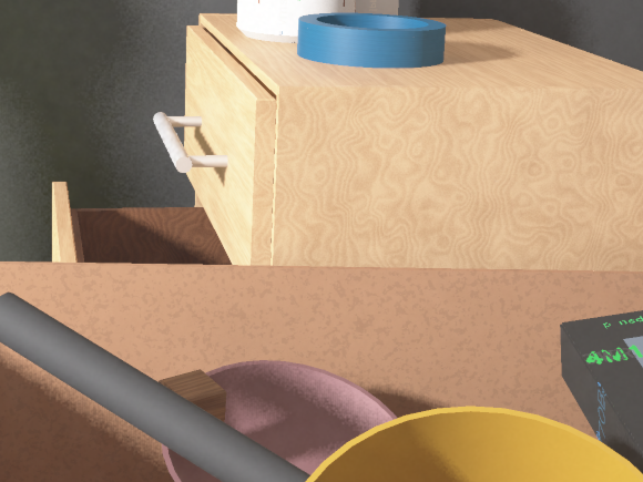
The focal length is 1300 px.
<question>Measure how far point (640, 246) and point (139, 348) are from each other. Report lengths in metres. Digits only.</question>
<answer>0.32</answer>
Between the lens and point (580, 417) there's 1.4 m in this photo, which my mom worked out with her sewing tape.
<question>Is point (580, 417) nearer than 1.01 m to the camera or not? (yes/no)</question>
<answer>No</answer>
